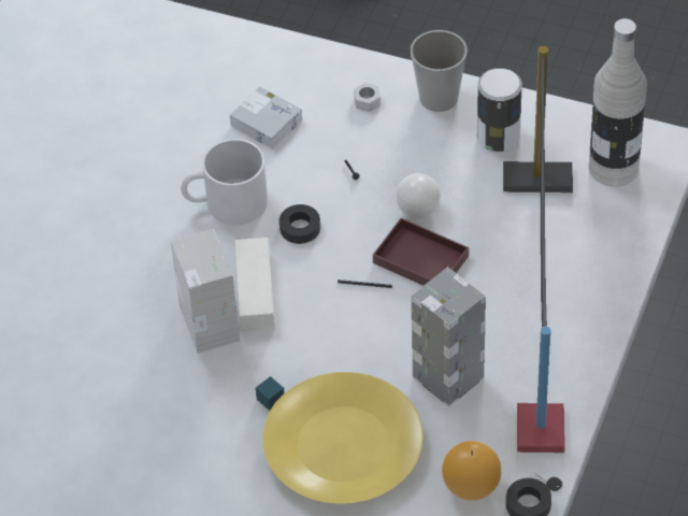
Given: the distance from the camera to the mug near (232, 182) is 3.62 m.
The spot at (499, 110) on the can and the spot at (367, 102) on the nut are 0.23 m apart.
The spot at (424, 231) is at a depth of 3.53 m.
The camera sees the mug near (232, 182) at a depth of 3.62 m.
